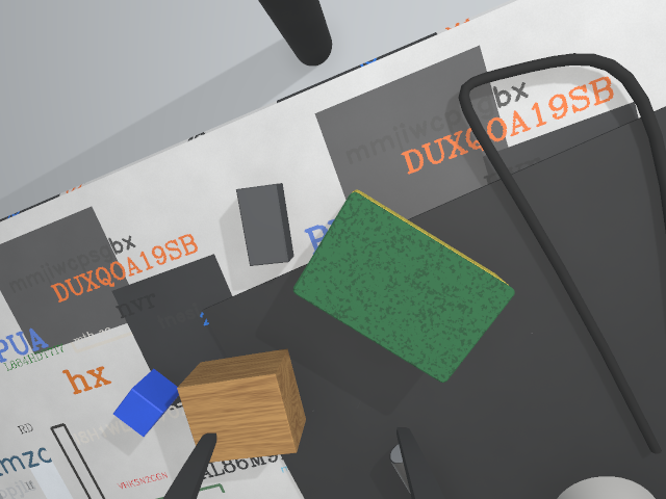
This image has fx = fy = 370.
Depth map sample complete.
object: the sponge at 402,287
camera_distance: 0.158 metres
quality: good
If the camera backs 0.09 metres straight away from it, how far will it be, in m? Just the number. 0.248
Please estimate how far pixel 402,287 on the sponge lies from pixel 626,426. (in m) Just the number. 0.141
